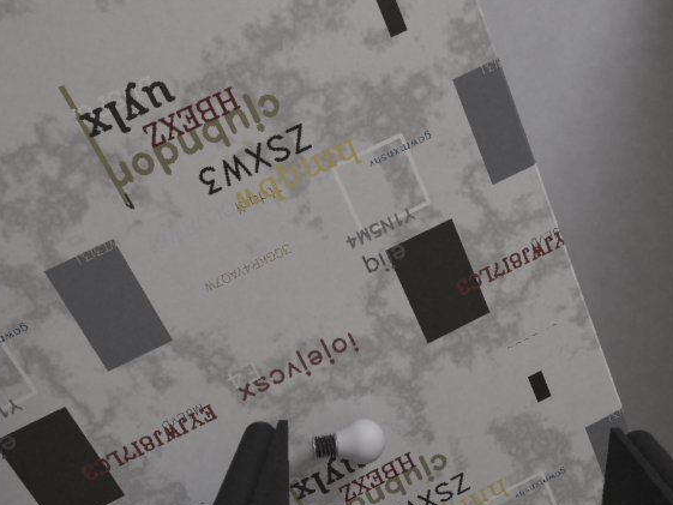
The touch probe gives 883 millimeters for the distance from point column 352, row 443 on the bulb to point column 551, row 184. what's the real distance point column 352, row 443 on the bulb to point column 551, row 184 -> You said it's 883 millimeters.
